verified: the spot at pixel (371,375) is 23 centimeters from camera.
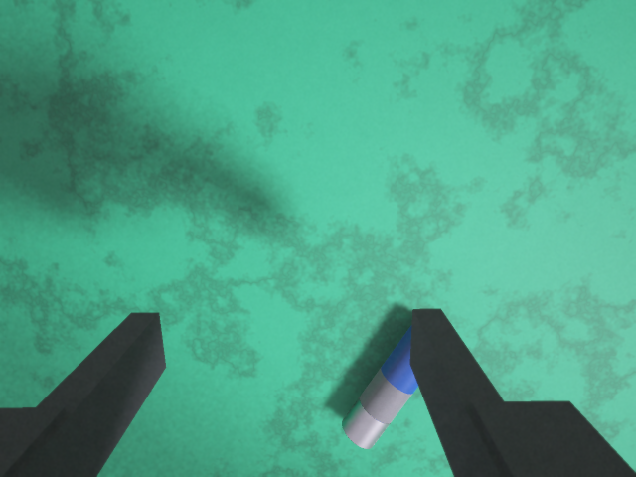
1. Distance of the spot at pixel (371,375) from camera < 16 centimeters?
no
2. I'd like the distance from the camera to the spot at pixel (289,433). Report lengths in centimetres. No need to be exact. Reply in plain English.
The spot at pixel (289,433) is at a depth of 24 centimeters.
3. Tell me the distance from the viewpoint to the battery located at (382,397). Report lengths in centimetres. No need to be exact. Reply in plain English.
The camera sees the battery located at (382,397) at a depth of 21 centimeters.
